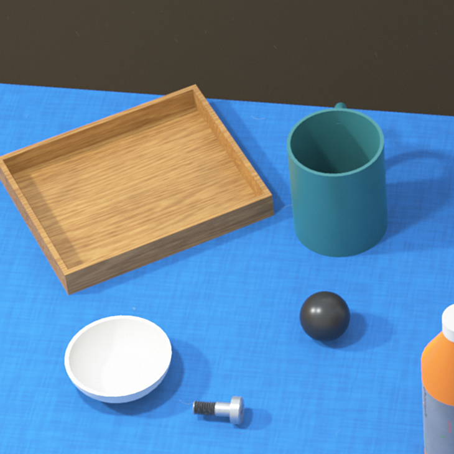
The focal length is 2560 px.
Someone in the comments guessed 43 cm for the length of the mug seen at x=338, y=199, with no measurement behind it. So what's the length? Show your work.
Distance ≈ 221.8 cm
Edge pixels: (332, 108), (345, 256)
Apparent size = √((345 - 332)² + (256 - 108)²) = 149 px
Actual size = distance × apparent size / focal length = 221.8 × 149 / 2560 = 12.9 cm
